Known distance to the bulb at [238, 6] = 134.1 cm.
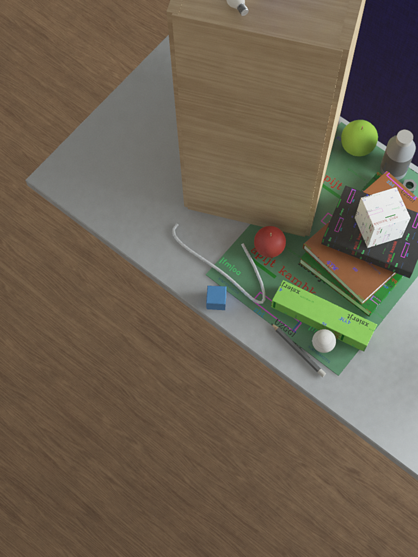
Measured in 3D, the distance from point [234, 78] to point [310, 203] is 41 cm.
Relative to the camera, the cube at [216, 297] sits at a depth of 185.7 cm.
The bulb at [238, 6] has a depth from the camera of 134.1 cm.
